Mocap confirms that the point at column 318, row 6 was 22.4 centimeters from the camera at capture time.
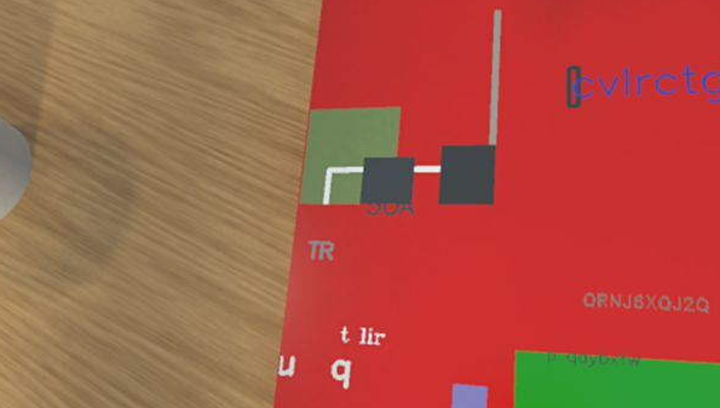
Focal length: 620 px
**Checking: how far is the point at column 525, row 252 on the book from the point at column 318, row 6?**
11.6 centimeters

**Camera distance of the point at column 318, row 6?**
22.4 centimeters

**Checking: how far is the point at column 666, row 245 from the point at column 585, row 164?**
3 centimeters

